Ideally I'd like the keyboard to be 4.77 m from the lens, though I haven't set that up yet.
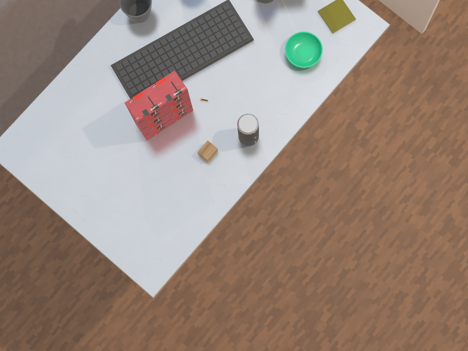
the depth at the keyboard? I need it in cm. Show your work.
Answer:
True size ~ 12.9 cm
Edges: (170, 32), (194, 73)
Size in pixels = sqrt((194 - 170)**2 + (73 - 32)**2) = 48 px
Focal length ~ 960 px
Depth = focal length * true size / size in pixels = 960 * 12.9 / 48 = 258.0 cm
